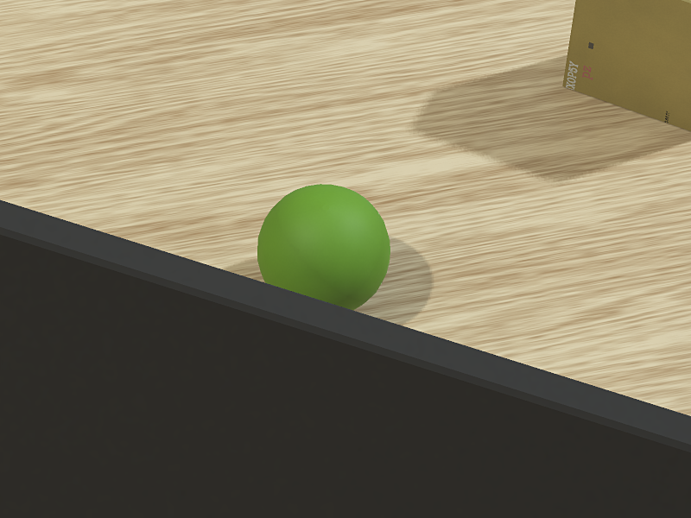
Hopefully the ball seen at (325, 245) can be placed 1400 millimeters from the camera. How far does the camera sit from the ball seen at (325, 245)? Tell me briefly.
About 1058 millimeters from the camera.
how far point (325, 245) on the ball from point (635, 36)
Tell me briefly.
189 millimeters
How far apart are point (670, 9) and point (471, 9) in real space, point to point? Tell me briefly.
Close to 127 millimeters.
